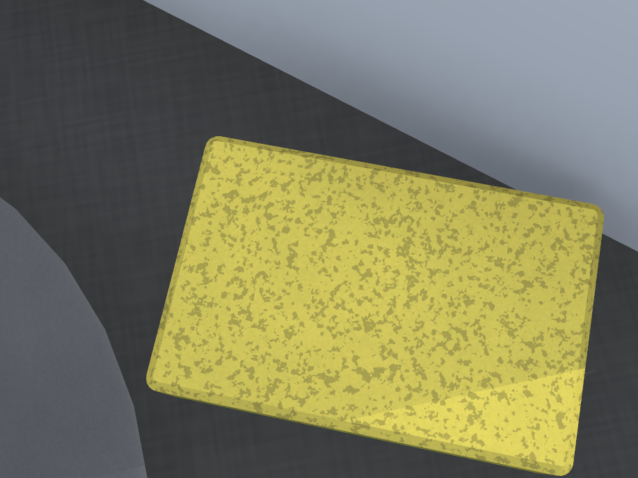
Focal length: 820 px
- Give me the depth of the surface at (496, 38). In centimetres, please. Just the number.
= 15.5
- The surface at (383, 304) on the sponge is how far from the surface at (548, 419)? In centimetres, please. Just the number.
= 4.3
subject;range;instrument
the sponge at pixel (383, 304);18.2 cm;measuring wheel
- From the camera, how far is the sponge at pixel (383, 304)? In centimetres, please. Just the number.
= 18.2
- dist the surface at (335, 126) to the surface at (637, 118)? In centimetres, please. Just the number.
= 8.8
